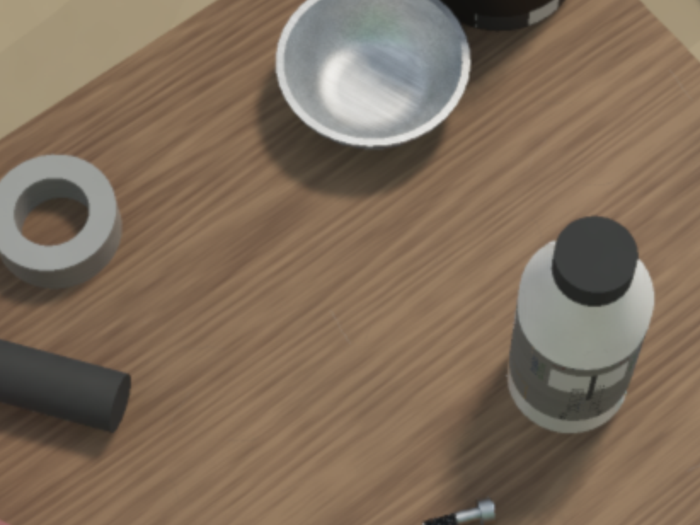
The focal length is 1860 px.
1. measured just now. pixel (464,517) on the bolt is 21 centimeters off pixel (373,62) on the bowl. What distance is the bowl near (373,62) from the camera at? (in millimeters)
That's 815 millimeters.
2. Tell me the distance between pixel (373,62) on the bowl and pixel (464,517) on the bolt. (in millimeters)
210 millimeters
